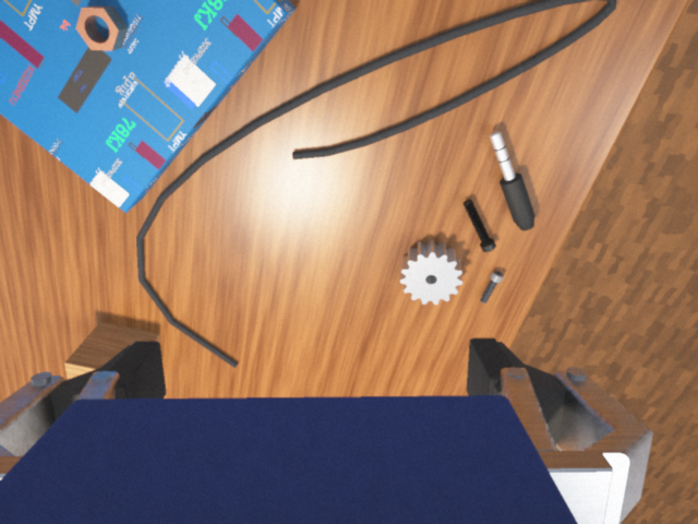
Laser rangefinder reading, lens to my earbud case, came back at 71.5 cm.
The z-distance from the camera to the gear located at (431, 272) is 32 cm.
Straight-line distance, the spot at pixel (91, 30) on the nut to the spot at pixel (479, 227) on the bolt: 23.9 cm.
